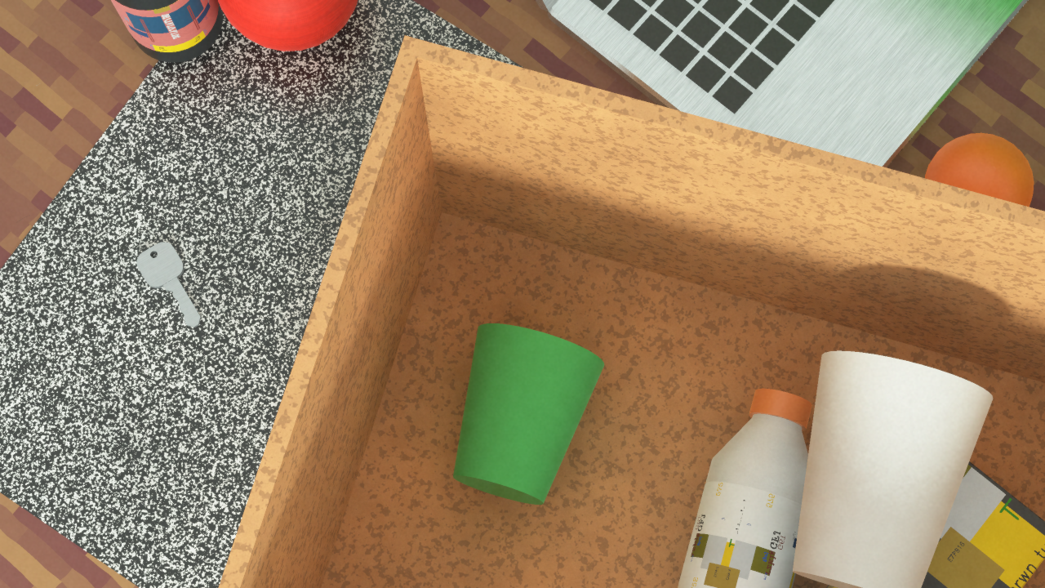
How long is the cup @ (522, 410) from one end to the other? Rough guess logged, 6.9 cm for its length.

8.6 cm

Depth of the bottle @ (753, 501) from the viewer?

80.1 cm

